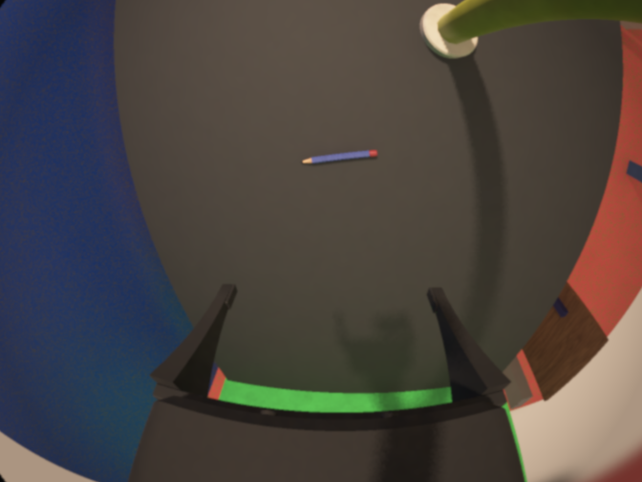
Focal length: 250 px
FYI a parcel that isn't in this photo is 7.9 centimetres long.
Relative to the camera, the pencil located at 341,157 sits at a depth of 37.1 centimetres.
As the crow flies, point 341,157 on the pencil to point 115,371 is 68.1 centimetres.
